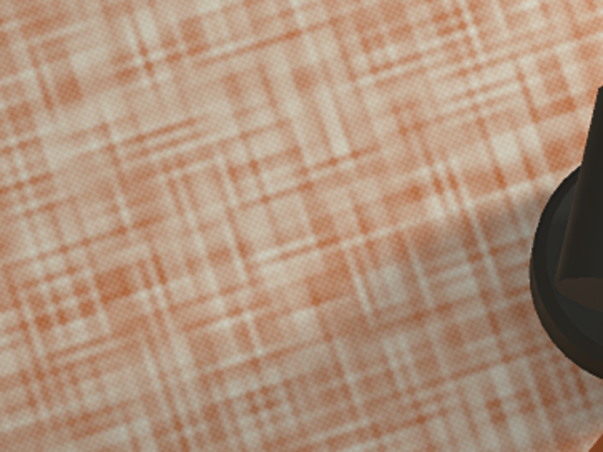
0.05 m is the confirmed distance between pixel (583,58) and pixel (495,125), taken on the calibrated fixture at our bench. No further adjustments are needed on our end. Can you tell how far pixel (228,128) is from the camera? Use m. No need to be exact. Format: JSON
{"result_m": 1.7}
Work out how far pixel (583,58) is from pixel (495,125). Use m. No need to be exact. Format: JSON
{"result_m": 0.05}
